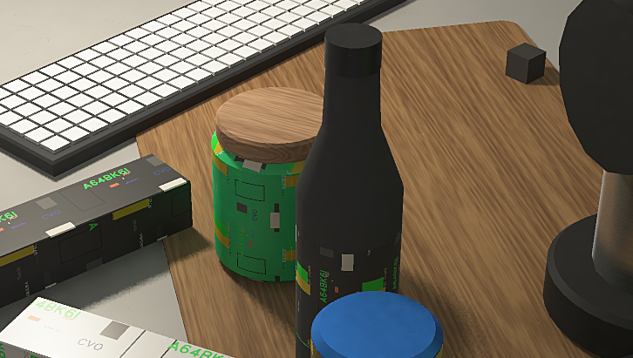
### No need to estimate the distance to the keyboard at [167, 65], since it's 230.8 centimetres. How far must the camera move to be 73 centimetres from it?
157.8 centimetres

